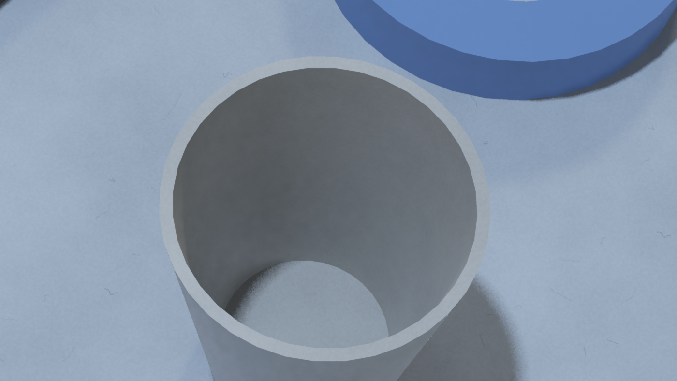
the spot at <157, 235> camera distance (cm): 51.9
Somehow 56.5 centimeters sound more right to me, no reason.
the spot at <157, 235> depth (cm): 51.9
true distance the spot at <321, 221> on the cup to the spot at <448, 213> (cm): 5.9
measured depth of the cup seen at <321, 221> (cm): 49.5
